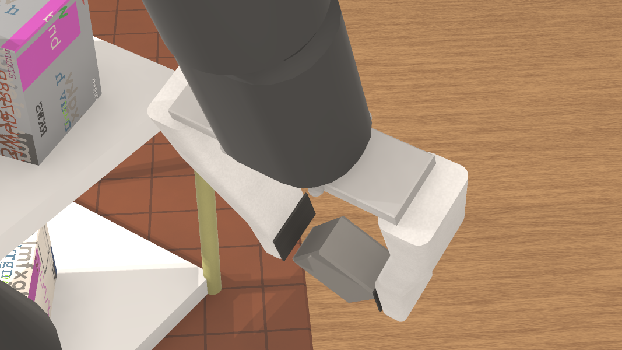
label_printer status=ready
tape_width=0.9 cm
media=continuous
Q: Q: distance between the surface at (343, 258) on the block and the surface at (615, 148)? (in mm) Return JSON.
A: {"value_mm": 1980}
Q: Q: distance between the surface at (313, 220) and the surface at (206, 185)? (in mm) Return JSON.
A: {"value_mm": 1450}
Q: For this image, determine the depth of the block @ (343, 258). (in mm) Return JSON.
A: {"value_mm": 401}
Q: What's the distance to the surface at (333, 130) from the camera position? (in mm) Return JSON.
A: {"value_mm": 300}
